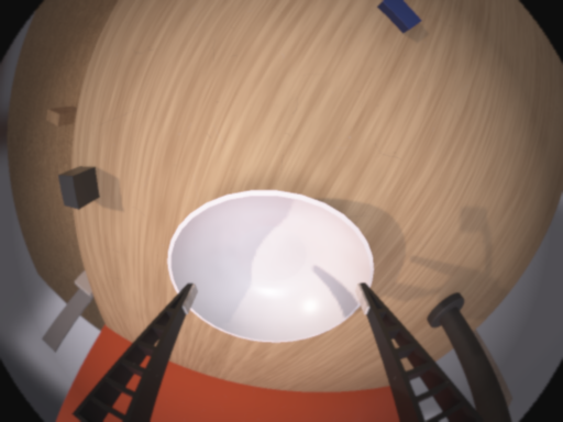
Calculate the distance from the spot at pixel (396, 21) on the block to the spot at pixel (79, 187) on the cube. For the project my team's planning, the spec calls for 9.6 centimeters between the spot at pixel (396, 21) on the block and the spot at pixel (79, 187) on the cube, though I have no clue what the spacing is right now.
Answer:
36.6 centimeters.
